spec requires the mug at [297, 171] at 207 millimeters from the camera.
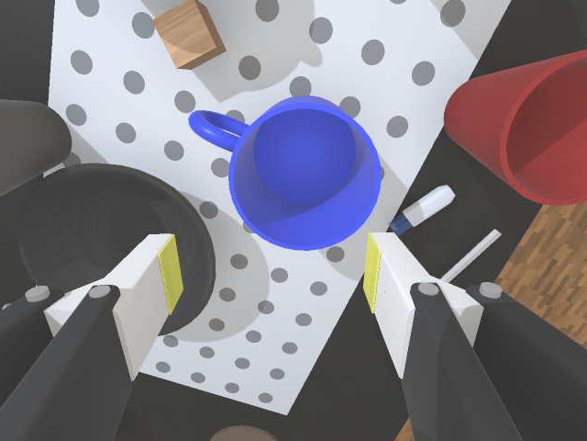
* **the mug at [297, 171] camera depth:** 266 millimeters
